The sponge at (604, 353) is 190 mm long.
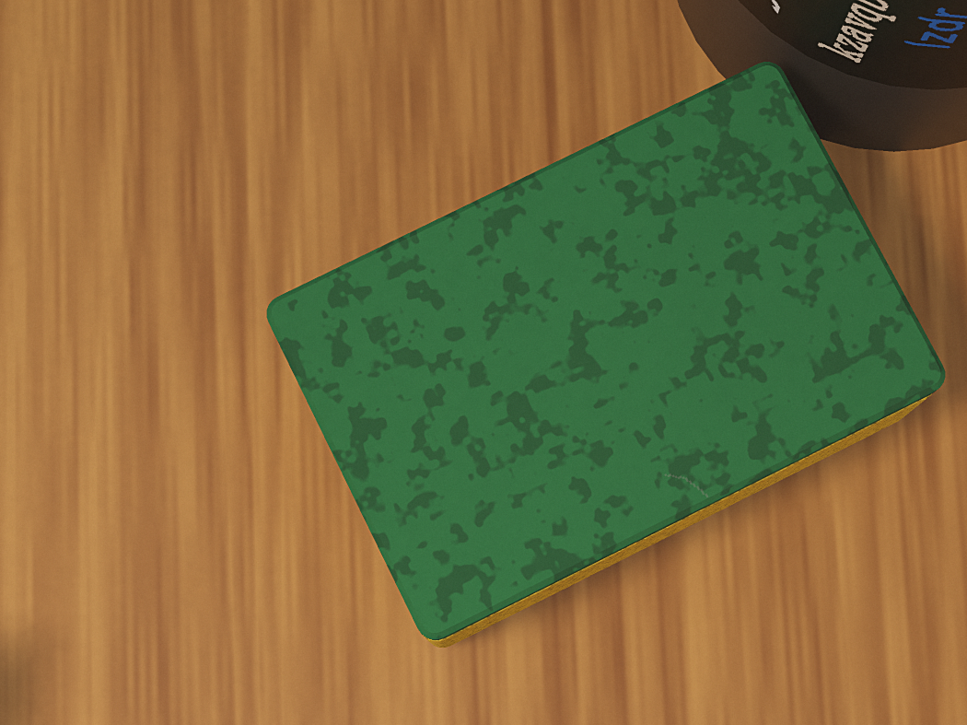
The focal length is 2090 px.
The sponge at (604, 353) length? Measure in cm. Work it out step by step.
Actual span = 19.0 cm (your figure)
Answer: 19.0 cm
